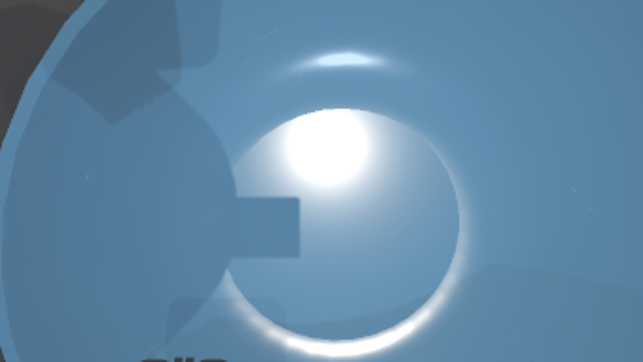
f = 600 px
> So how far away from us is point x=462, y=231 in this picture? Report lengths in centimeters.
16.8
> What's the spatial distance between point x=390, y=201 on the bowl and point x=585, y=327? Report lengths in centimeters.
5.5
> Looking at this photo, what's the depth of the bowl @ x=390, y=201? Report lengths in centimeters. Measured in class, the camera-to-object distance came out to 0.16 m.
16
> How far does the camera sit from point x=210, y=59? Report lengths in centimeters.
13.7
